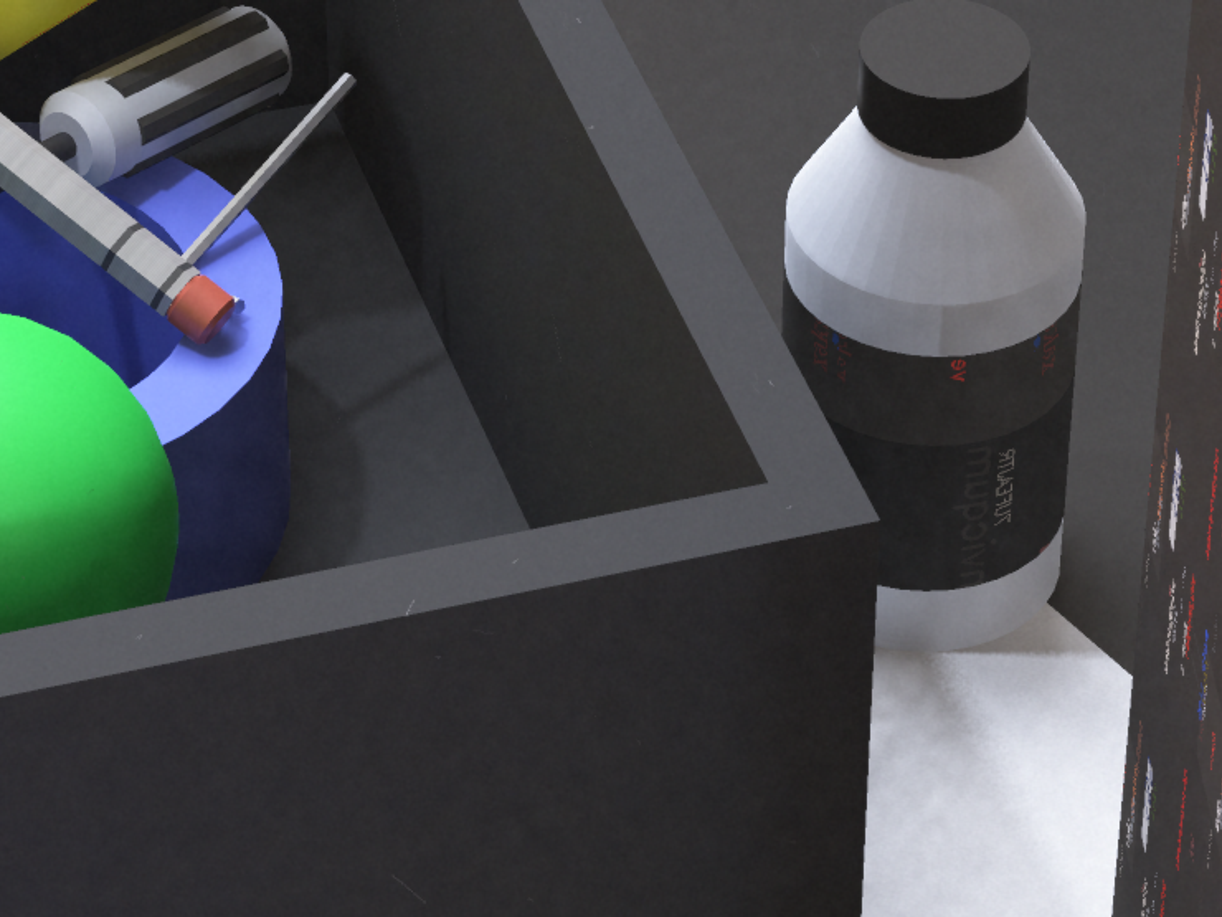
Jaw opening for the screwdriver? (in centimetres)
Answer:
About 2 centimeters
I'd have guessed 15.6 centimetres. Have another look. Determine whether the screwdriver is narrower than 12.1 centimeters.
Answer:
Yes
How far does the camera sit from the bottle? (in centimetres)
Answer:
About 101.4 centimeters
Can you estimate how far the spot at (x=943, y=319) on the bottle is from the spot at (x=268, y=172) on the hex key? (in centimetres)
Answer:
About 13.8 centimeters
